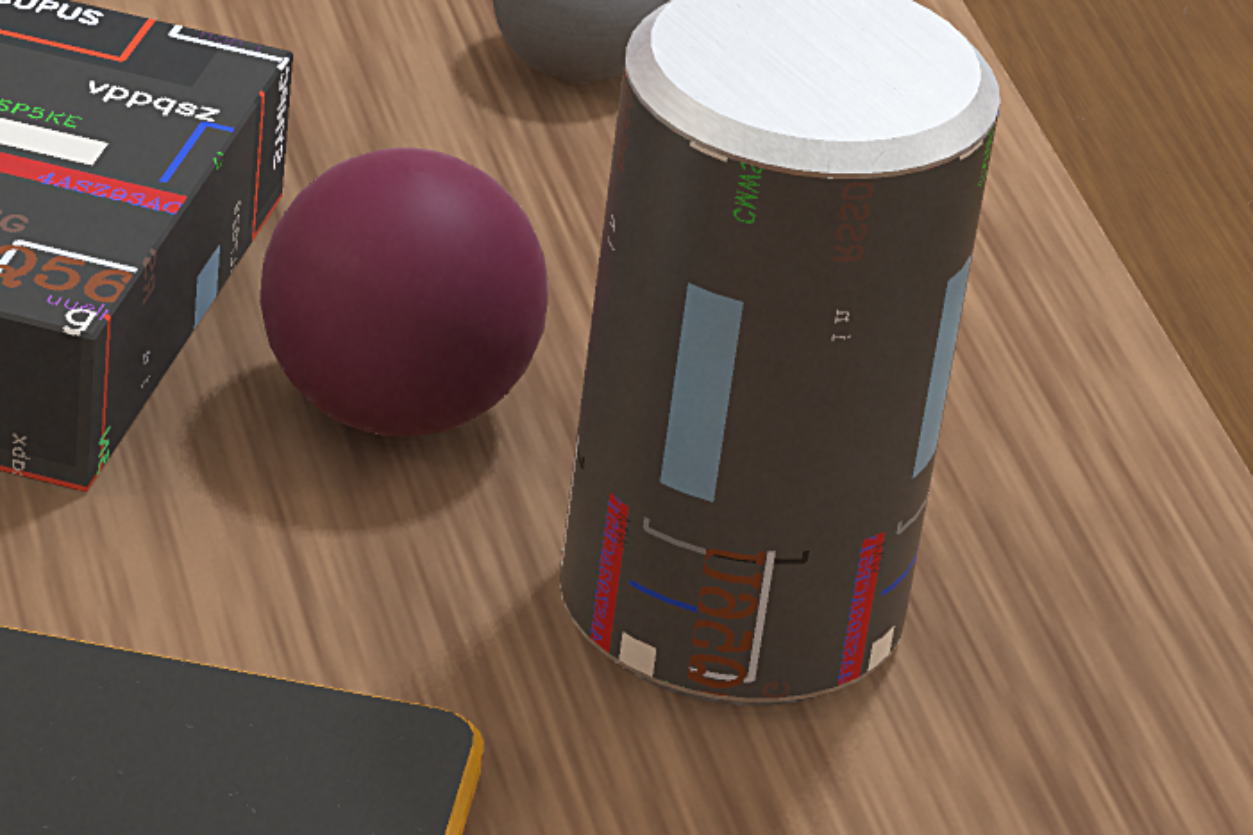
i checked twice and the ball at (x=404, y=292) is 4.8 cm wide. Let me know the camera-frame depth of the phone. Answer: approximately 69.7 cm
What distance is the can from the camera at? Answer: approximately 69.1 cm
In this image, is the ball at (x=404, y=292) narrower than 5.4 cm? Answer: yep
